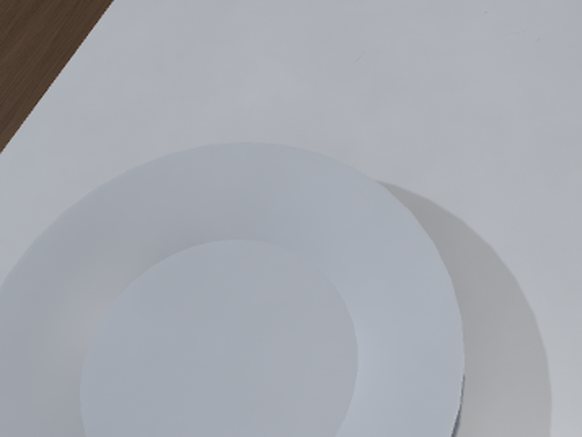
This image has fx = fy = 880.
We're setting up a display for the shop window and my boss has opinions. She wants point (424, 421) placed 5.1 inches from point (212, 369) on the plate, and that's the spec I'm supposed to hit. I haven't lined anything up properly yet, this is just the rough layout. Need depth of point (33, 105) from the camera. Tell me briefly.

Somewhere near 52.7 inches.

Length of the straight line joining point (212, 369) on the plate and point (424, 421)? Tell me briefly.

3.8 inches

